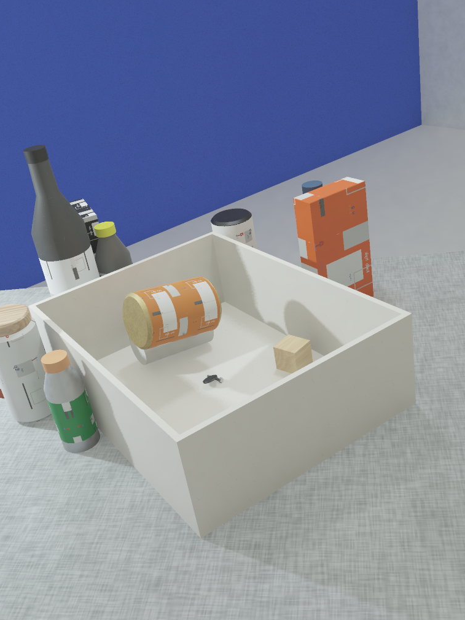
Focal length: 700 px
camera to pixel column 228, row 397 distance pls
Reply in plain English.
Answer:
The camera is 34.5 inches from pixel column 228, row 397.
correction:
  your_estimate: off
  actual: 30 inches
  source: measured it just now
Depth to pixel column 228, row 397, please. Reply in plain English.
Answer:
30 inches.
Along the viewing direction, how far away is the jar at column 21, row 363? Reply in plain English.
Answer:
That's 29.3 inches.
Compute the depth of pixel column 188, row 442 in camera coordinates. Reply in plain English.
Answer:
The camera is 21.7 inches from pixel column 188, row 442.
